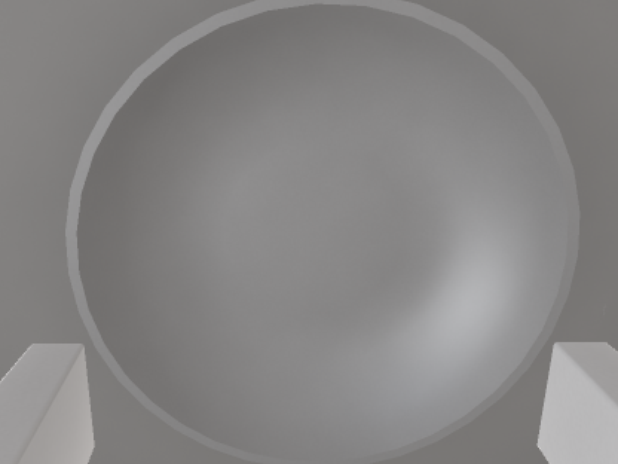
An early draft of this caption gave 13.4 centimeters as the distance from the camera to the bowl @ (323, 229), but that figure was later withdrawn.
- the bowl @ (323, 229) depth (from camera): 18.9 centimeters.
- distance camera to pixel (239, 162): 18 centimeters.
